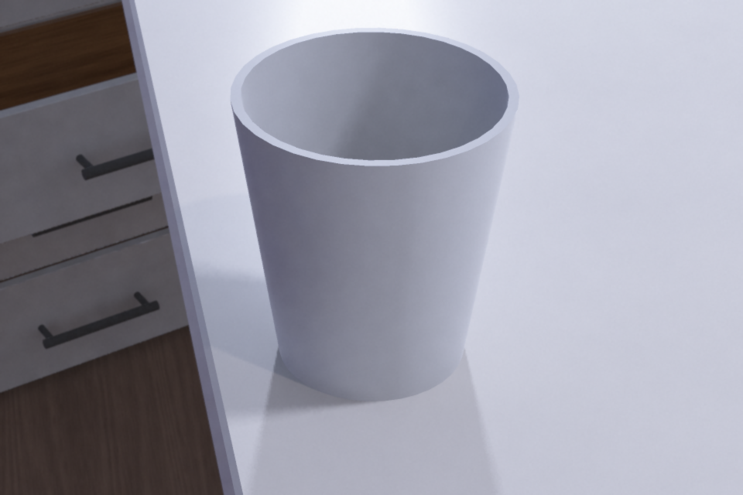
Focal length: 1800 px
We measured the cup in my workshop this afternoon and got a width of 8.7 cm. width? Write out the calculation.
Real span ≈ 8.7 cm, as given
Answer: 8.7 cm
